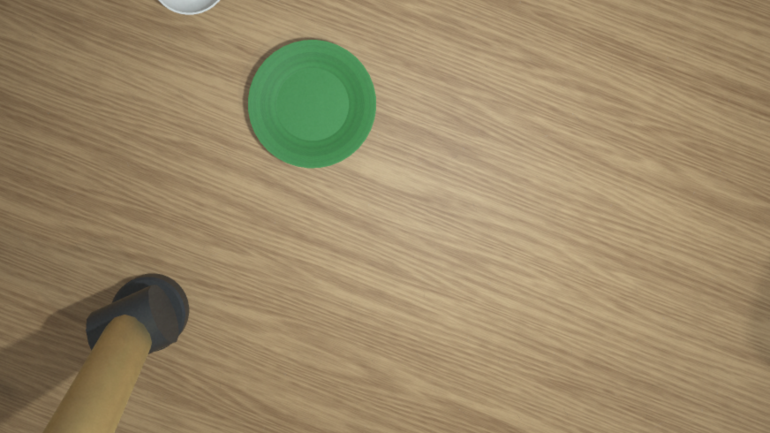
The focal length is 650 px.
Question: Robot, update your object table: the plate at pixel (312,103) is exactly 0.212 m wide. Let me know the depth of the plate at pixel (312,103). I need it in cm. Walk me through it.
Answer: Real size ≈ 21.2 cm (given)
Opposite edges: (248, 103), (375, 103)
Apparent size = 375 - 248 = 127 px
Distance from the camera = focal length · real size / apparent size = 650 · 21.2 / 127 = 108.5 cm
